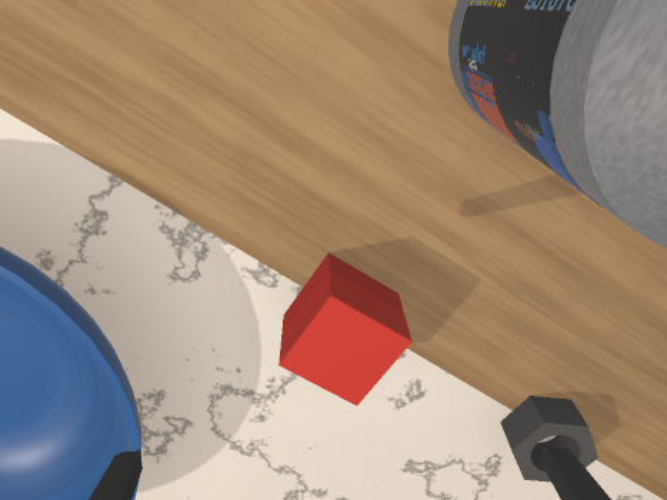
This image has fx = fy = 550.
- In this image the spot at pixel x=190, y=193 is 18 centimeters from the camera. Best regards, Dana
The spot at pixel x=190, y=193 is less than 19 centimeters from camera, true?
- Yes.
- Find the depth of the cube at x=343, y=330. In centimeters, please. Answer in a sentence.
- Relative to the camera, the cube at x=343, y=330 sits at a depth of 17 centimeters.
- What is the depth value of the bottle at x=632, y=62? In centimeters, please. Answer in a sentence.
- The bottle at x=632, y=62 has a depth from the camera of 8 centimeters.
